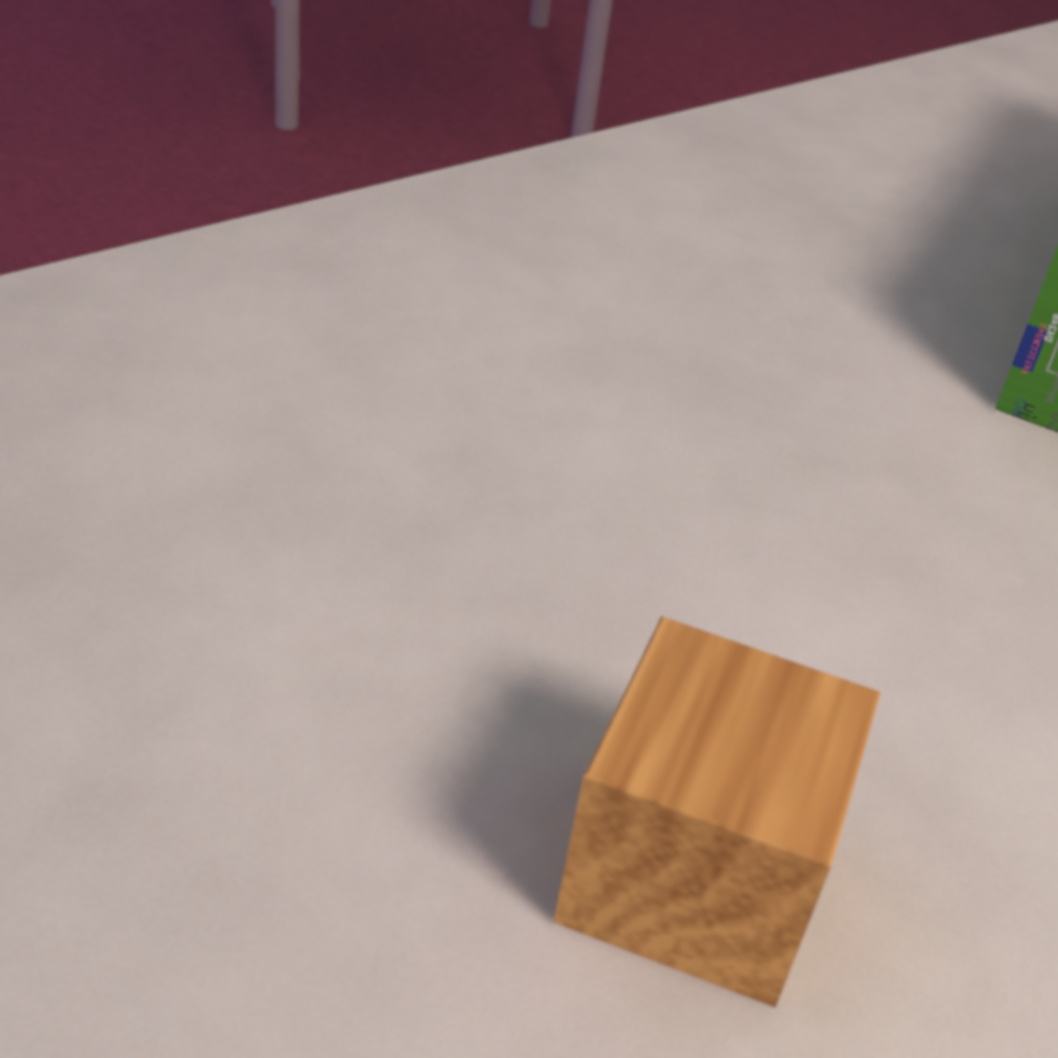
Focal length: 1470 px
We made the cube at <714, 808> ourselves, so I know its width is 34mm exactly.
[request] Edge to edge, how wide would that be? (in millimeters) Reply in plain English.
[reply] 34mm wide.
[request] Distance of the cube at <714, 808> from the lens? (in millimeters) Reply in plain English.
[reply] 194mm from the camera.
